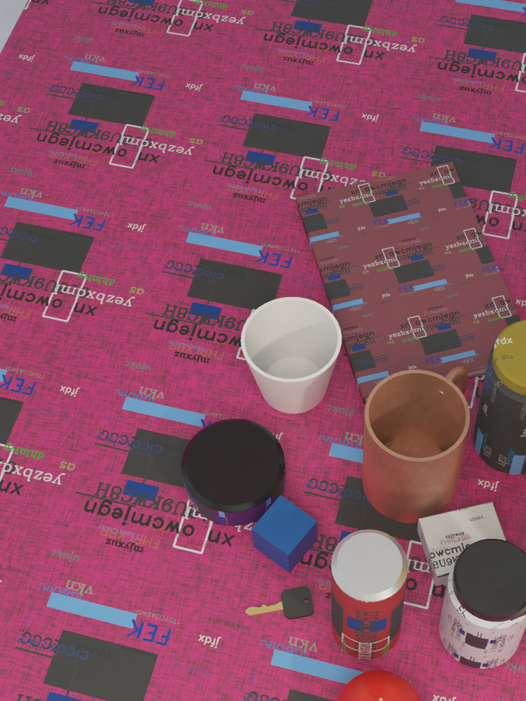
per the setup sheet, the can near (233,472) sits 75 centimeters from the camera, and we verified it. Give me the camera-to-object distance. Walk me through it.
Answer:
Distance from the camera = 75.0 cm, as given
No estimate is needed, so the answer is 75.0 cm.
